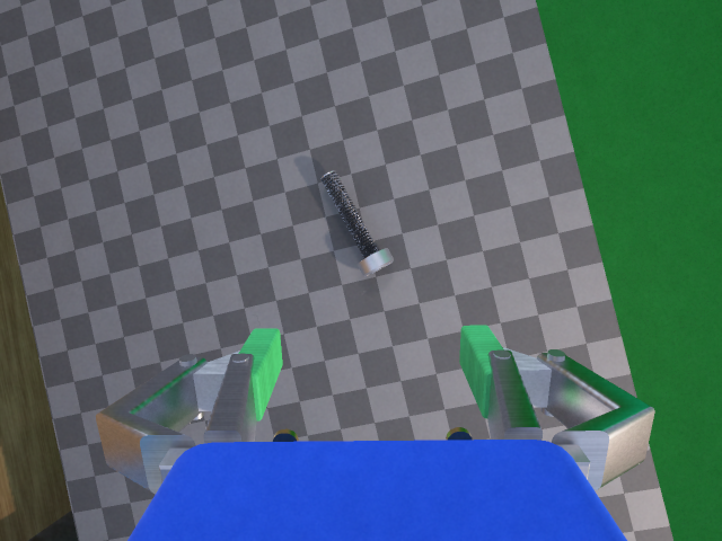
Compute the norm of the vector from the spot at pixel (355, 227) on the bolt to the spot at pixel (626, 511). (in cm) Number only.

32.9

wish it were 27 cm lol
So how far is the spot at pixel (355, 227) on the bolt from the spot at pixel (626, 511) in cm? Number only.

32.9

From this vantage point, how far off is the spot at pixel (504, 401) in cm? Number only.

9.5

